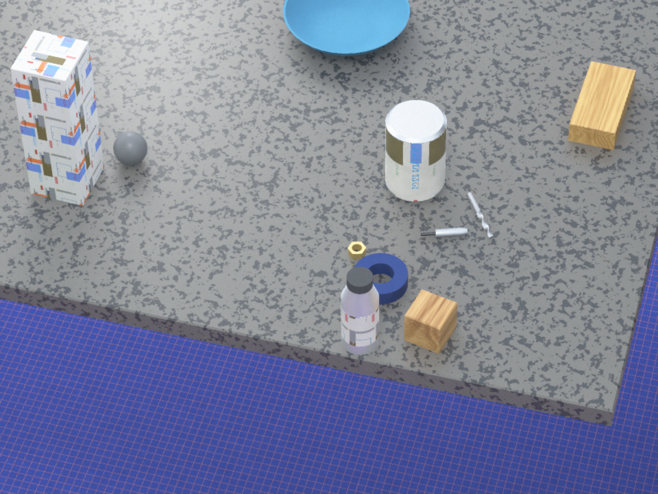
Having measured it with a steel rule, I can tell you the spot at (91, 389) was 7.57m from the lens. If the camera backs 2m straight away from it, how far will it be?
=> That comes to 9.57m.
